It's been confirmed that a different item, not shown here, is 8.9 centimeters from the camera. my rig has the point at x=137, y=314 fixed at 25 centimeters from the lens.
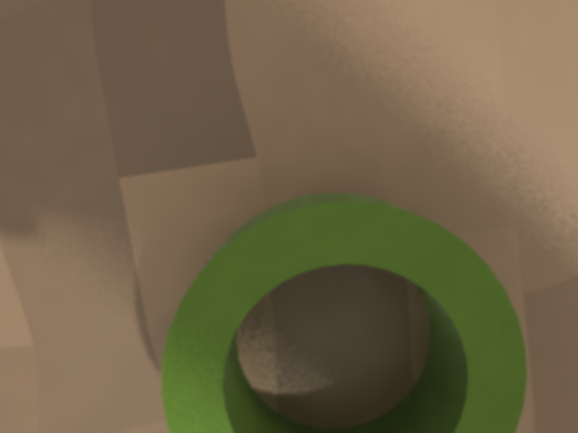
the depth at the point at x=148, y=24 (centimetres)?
Approximately 23.9 centimeters
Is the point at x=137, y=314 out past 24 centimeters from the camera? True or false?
True
